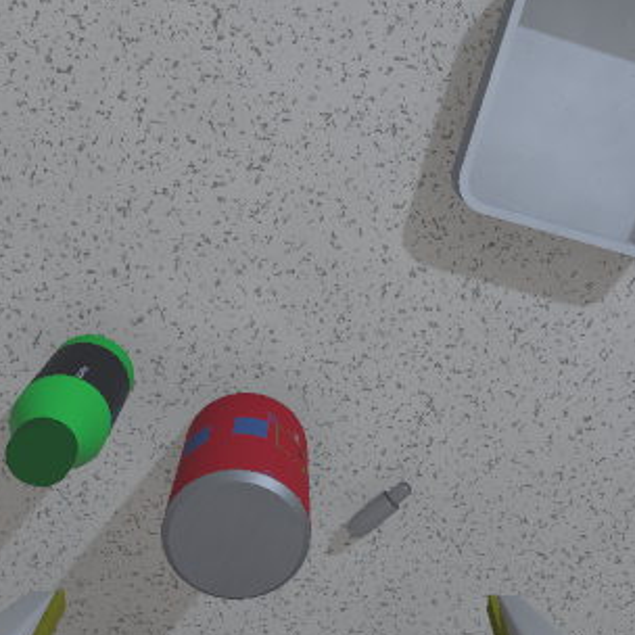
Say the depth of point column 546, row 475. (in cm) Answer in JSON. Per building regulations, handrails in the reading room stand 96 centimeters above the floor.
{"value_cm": 52.3}

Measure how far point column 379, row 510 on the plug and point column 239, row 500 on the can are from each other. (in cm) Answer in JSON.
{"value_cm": 13.9}

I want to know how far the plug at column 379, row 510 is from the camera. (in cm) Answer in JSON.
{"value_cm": 51.1}

